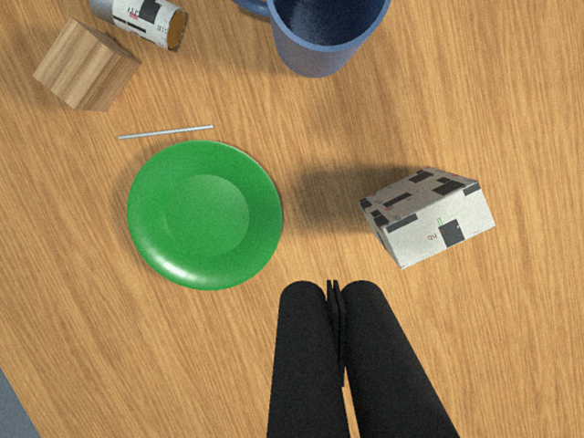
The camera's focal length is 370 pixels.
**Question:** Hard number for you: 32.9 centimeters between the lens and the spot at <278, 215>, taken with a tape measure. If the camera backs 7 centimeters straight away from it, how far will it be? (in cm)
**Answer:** 39.9 centimeters

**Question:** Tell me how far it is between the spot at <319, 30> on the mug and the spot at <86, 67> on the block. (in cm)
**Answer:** 18.2 centimeters

